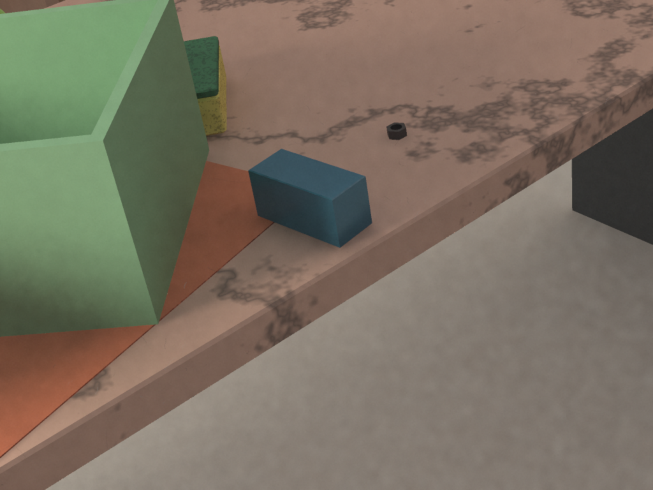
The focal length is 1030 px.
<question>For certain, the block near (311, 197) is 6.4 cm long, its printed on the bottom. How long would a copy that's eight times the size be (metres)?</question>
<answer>0.512 m</answer>
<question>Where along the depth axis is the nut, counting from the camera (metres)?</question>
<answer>0.568 m</answer>
